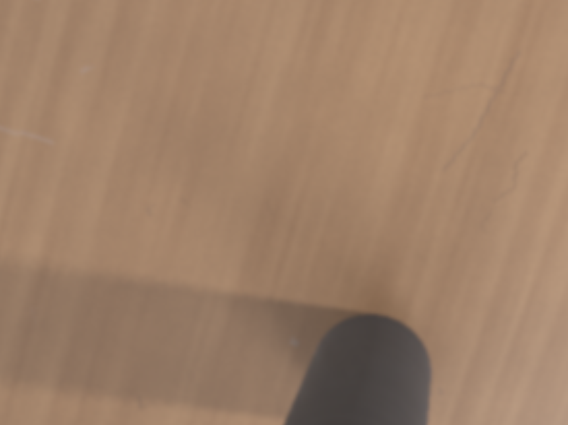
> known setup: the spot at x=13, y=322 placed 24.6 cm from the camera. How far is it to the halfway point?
That would be 12.3 cm.
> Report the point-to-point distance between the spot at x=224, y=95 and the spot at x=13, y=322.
Taking depth into account, the spot at x=224, y=95 and the spot at x=13, y=322 are 6.5 cm apart.
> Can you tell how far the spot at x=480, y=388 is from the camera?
The spot at x=480, y=388 has a depth from the camera of 23.4 cm.
